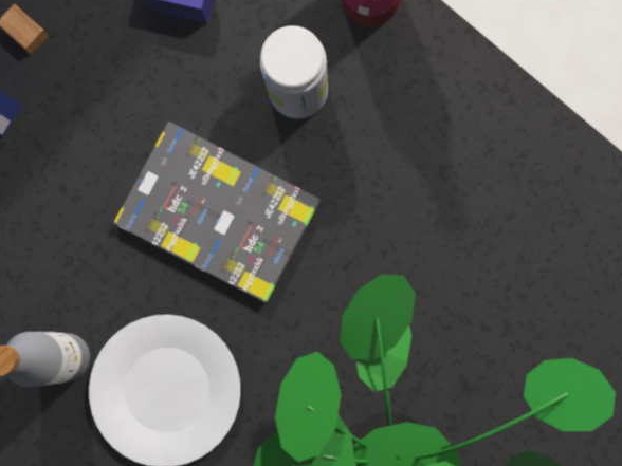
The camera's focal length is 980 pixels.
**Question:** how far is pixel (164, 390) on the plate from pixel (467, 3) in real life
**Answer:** 1.176 m

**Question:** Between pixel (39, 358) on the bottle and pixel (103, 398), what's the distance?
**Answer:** 0.164 m

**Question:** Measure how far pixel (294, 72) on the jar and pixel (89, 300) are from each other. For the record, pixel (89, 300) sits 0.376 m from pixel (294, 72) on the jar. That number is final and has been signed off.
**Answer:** 0.376 m

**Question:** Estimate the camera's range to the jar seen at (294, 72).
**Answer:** 1.058 m

